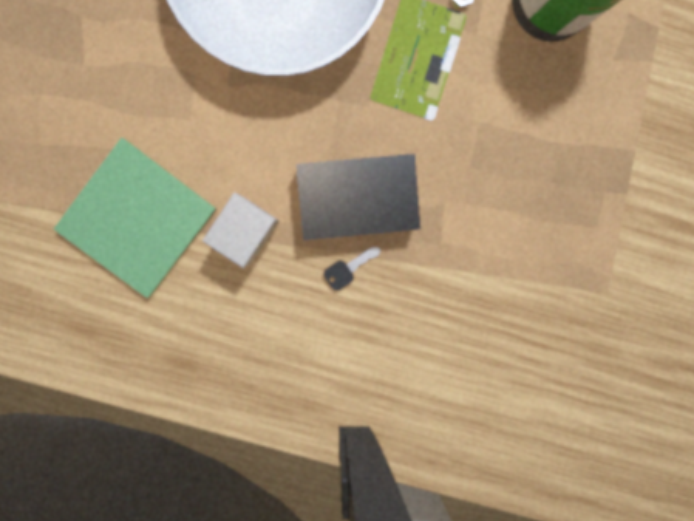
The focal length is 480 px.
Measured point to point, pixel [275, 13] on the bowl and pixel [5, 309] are 316 millimetres apart.
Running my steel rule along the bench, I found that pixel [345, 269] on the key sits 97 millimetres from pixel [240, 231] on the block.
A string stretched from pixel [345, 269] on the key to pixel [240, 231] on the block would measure 97 millimetres.
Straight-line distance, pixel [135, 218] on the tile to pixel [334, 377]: 208 millimetres.
